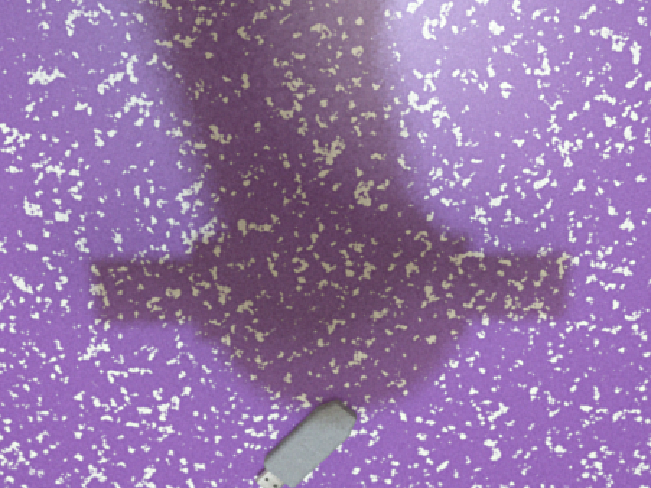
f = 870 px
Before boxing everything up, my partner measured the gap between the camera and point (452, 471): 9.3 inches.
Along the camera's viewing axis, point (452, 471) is 9.3 inches out.
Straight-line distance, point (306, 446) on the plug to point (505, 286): 2.6 inches.
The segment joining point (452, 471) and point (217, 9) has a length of 5.3 inches.
